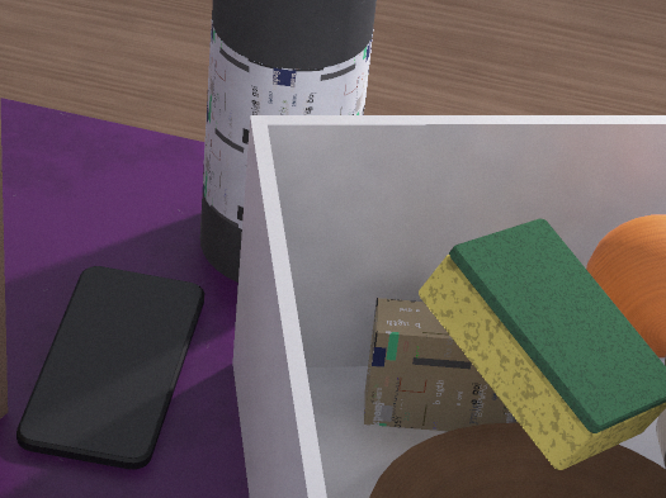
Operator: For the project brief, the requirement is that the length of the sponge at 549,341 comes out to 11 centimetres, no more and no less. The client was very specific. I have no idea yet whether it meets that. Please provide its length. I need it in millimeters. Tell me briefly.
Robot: About 117 mm, I think.
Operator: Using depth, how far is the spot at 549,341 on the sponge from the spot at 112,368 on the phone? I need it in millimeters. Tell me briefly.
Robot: Straight line: 301 mm.
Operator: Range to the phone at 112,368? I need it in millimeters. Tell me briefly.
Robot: Somewhere near 1196 mm.
